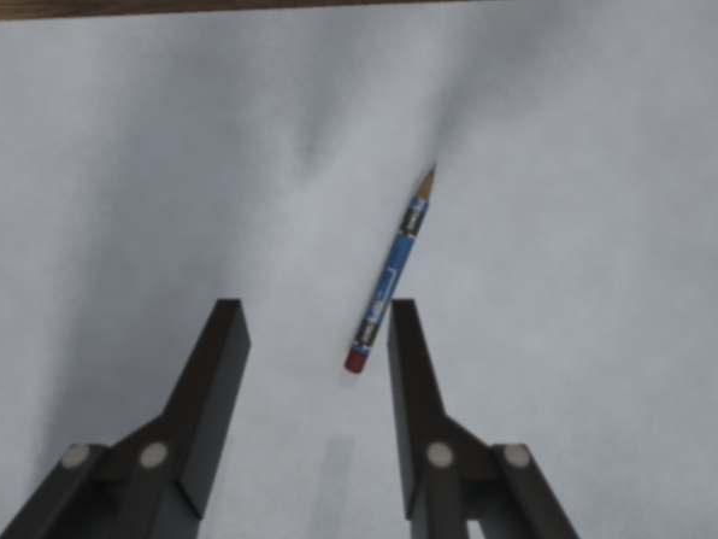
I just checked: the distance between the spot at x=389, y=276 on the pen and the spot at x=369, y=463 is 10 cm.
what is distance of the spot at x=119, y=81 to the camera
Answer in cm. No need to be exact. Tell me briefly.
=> 19 cm.
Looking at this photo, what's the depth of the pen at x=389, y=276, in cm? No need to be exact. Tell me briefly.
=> The camera is 19 cm from the pen at x=389, y=276.
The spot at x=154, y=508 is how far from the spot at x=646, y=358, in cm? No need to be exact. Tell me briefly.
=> It comes to 23 cm.
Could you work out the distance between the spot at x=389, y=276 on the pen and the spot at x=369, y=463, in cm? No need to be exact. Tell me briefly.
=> I get 10 cm.
